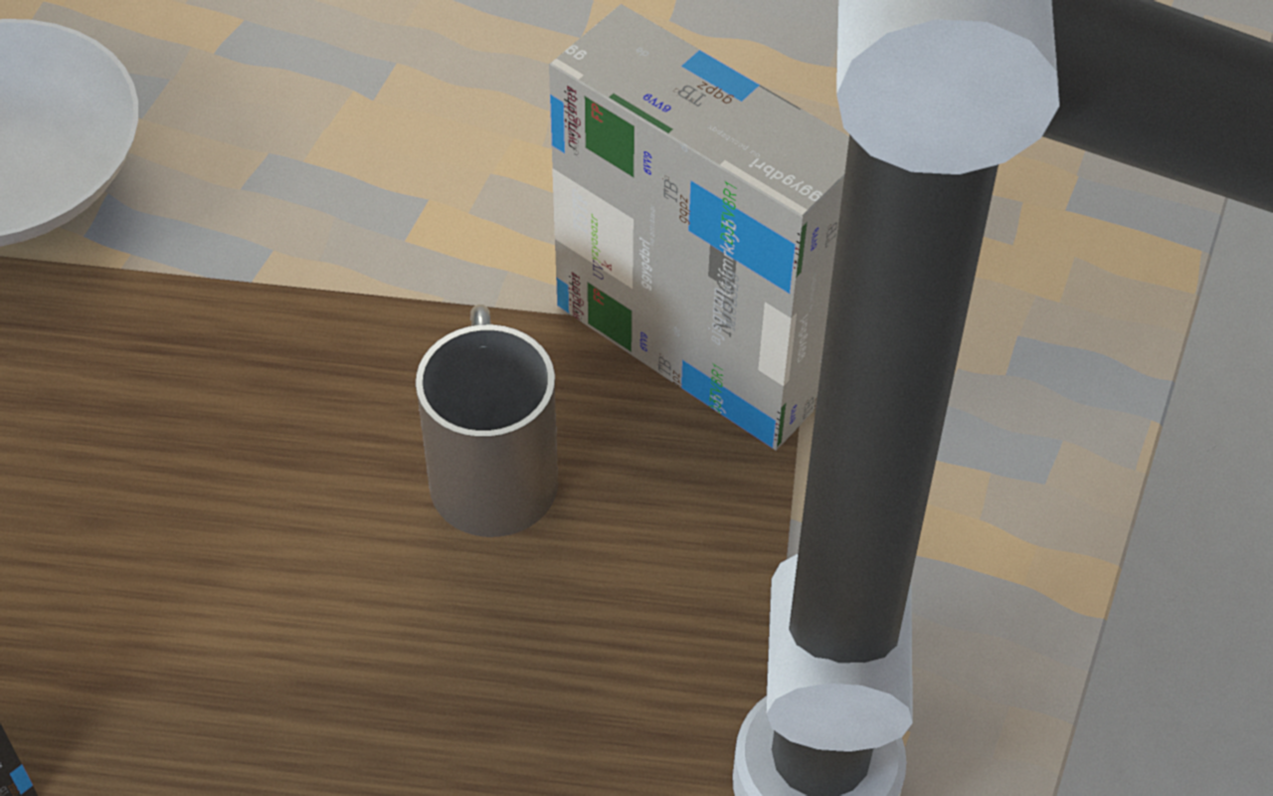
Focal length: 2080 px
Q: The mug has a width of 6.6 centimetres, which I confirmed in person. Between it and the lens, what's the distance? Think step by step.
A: Physical span ≈ 6.6 cm (as stated)
Endpoints: (421, 429), (554, 412)
Span in the image = √((554 − 421)² + (429 − 412)²) = 134 px
Depth = focal length × physical span ÷ span in the image = 2080 × 6.6 ÷ 134 = 102.4 cm
